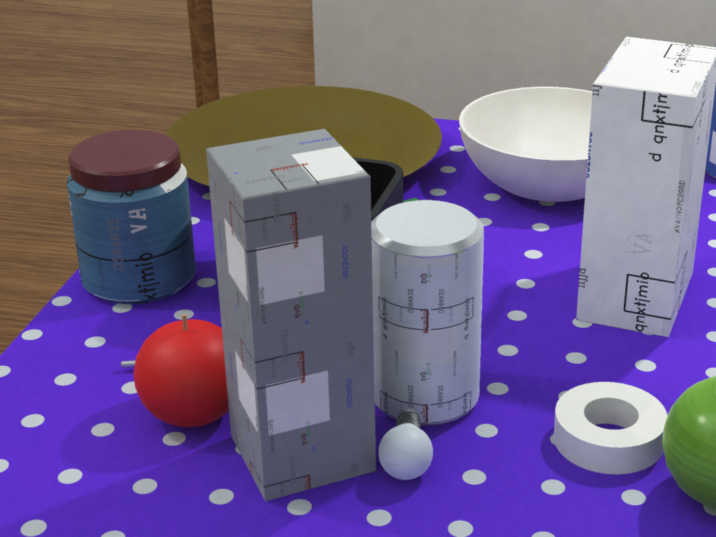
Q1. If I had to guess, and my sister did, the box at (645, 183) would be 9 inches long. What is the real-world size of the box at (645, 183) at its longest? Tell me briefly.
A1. Approximately 7.6 inches.

